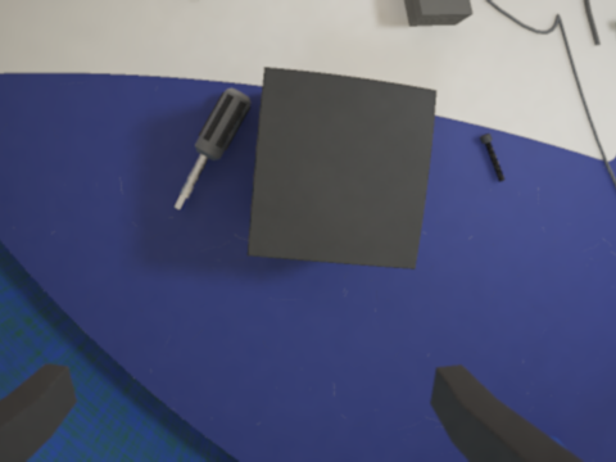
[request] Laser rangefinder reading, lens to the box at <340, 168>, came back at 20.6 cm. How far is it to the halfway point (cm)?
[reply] 10.3
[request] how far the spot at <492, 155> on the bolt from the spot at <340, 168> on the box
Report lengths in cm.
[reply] 15.5
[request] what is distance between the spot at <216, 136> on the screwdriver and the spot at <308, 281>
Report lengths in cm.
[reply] 12.5
